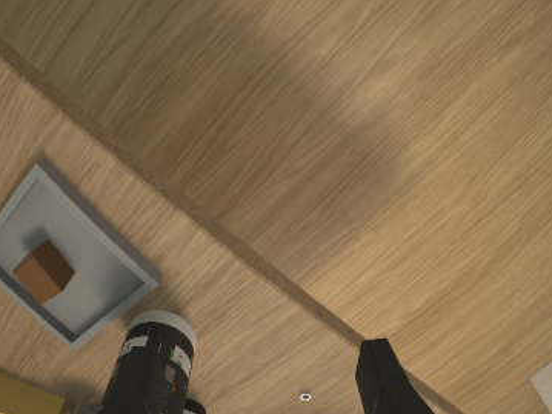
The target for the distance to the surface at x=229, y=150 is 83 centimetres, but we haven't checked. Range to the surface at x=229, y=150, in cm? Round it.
96 centimetres
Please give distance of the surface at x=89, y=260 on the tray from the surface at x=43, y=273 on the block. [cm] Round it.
4 centimetres
